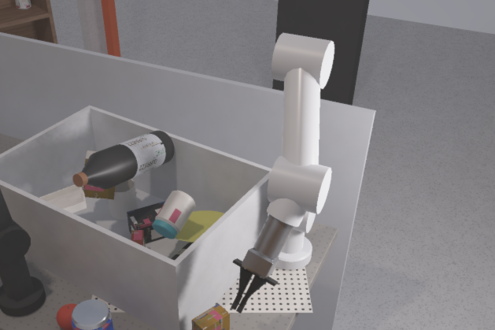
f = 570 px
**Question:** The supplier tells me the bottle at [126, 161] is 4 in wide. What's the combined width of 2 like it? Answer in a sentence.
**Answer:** That would be 8 in.

